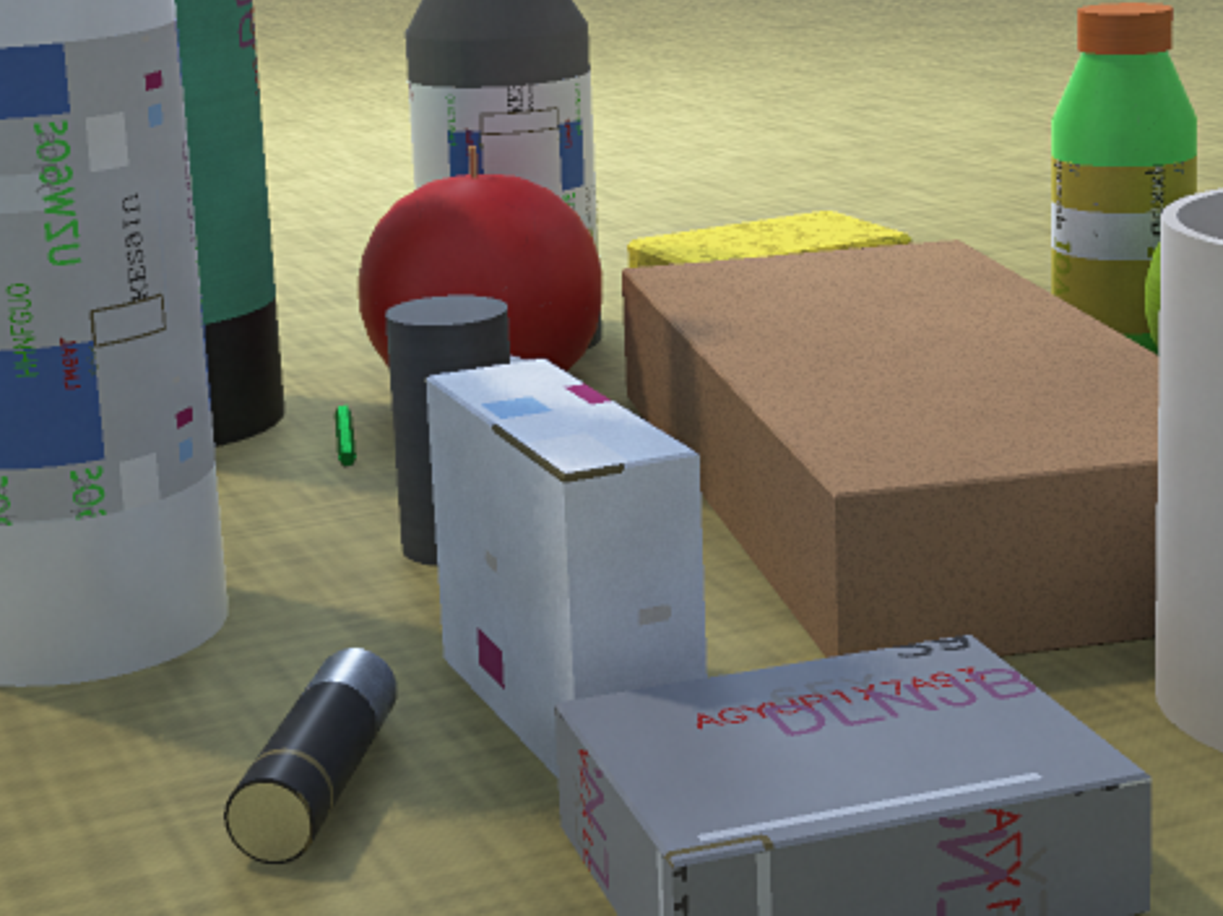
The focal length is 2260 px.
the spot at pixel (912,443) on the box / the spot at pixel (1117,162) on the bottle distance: 0.22 m.
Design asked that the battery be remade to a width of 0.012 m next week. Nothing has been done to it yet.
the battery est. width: 0.017 m.
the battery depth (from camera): 0.447 m.
